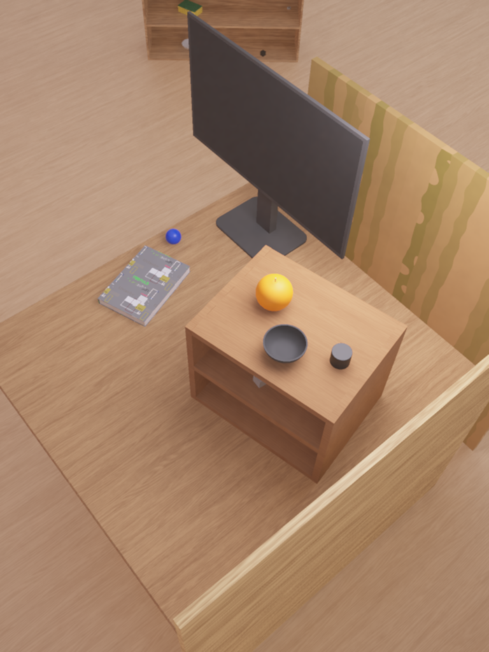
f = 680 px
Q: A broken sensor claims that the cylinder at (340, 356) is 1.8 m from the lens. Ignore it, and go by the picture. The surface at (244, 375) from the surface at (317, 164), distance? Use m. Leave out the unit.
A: 0.5
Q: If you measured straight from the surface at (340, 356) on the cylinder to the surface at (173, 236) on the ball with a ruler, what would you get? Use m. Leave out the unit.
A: 0.72
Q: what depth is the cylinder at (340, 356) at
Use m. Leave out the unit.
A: 1.29
